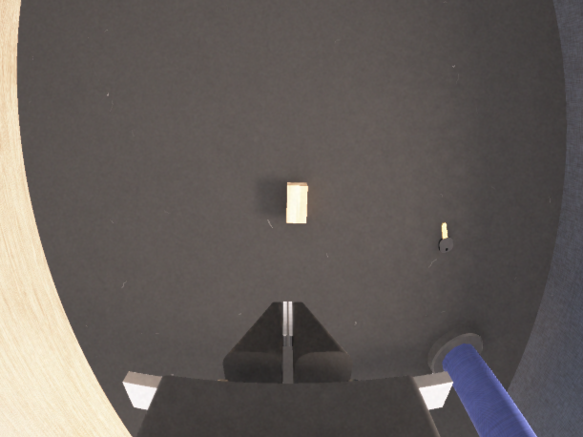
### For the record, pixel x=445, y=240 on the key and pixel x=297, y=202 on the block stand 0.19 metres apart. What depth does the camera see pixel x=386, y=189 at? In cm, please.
33.1 centimeters.

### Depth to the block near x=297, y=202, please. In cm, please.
31.5 centimeters from the camera.

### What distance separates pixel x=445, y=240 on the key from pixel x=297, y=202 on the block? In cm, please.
I'll go with the given 19 centimeters.

